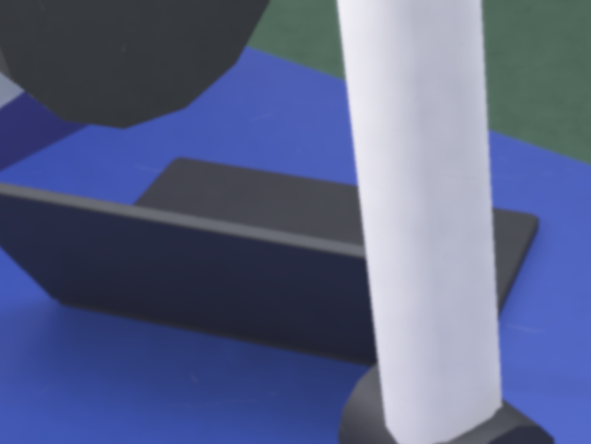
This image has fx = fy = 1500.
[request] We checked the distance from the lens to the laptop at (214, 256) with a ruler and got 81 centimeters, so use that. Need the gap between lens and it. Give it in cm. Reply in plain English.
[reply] Depth: 81 centimeters.
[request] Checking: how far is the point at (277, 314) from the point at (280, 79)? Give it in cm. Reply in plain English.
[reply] I get 41.5 centimeters.
